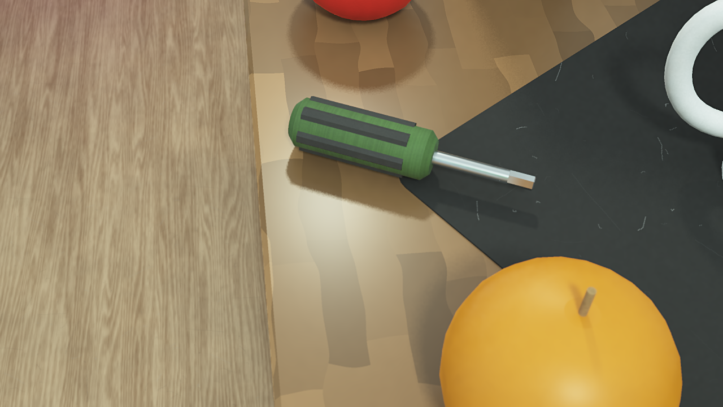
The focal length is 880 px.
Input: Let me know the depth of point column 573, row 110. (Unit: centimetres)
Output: About 38.2 cm.
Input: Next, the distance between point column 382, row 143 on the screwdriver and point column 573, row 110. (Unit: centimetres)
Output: Roughly 9.6 cm.
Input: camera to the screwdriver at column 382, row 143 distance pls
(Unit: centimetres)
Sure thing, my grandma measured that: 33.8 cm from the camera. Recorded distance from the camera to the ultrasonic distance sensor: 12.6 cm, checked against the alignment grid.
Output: No need to estimate: it's 33.8 cm.
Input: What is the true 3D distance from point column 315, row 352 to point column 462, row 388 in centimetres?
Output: 7 cm
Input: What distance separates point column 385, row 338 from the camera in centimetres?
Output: That's 30.3 cm.
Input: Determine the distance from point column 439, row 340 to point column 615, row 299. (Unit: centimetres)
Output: 7.8 cm
